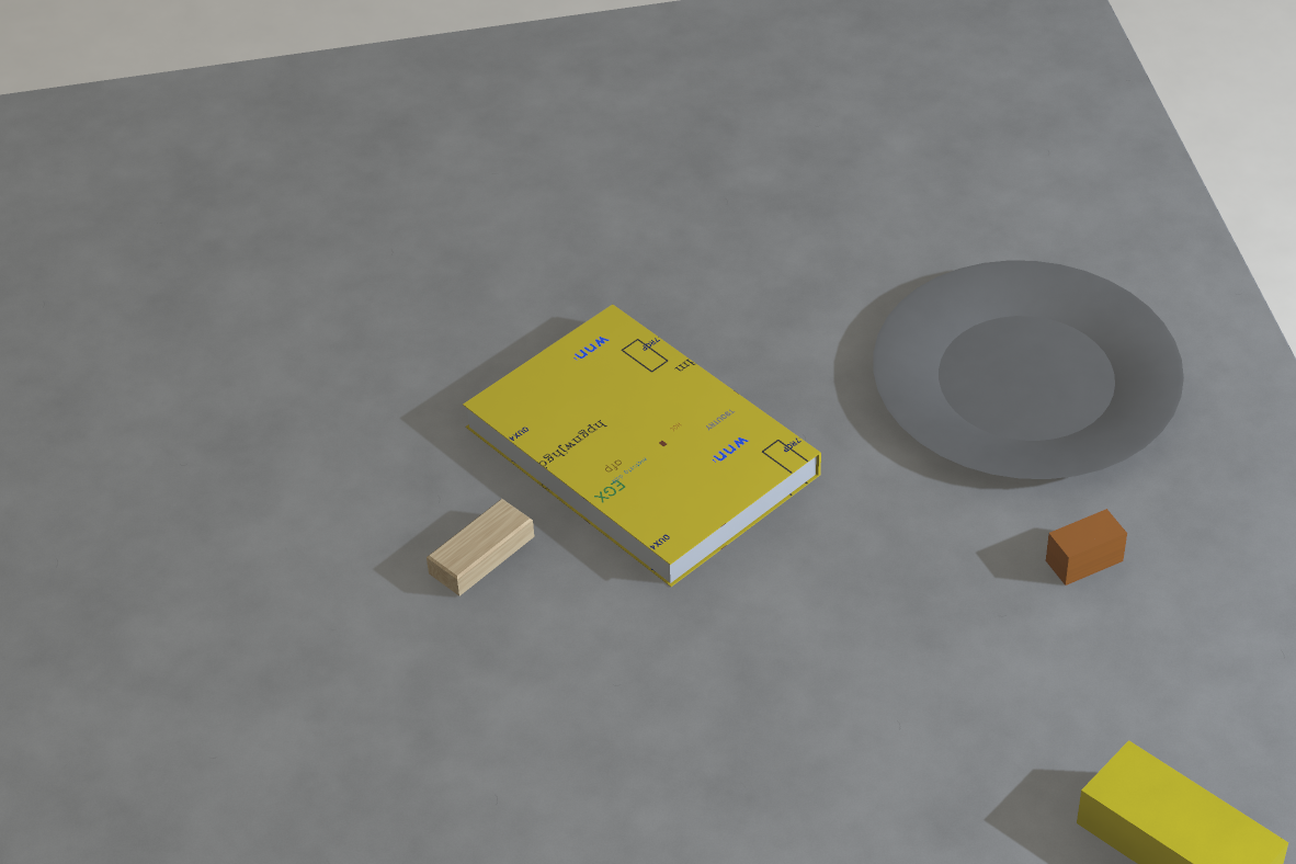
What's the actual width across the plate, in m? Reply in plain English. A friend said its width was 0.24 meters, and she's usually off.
The plate measures 0.21 meters across.
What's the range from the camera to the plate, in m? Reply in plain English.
The range from the camera to the plate is 1.75 meters.
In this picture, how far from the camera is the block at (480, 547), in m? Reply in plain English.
The block at (480, 547) is at a depth of 1.63 meters.
